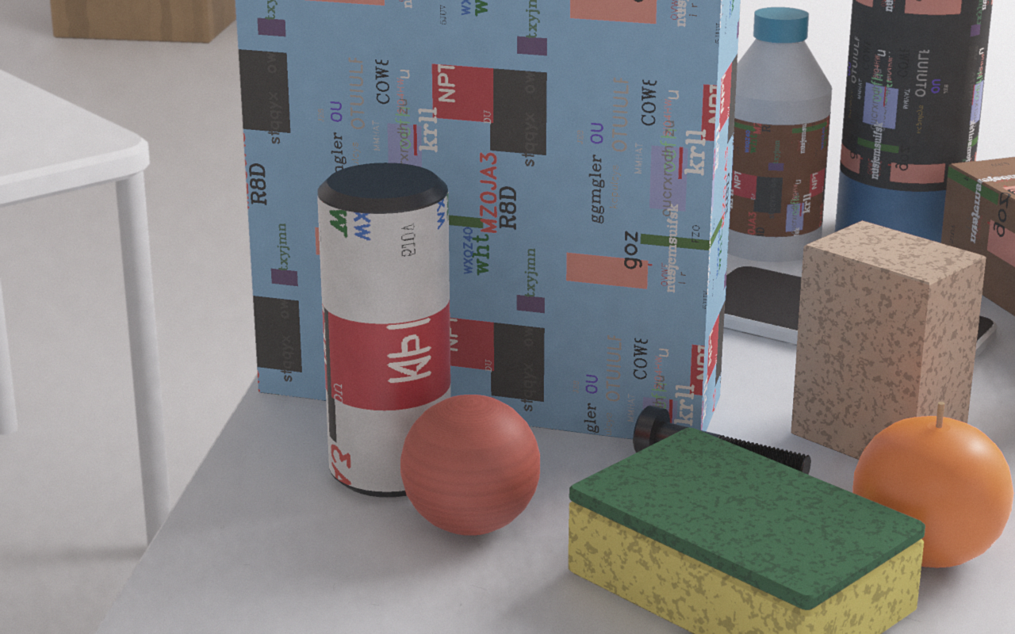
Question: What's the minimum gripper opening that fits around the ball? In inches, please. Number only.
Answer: 2.2

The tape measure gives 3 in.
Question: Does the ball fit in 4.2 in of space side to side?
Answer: Yes

